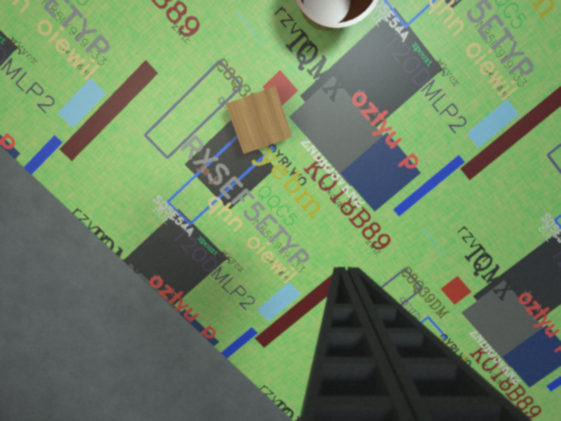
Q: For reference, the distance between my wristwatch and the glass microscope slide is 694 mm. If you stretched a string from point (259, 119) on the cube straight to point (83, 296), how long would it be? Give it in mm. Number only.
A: 1008
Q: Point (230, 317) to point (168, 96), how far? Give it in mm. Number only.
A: 230
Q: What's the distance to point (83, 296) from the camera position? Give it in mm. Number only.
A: 1153
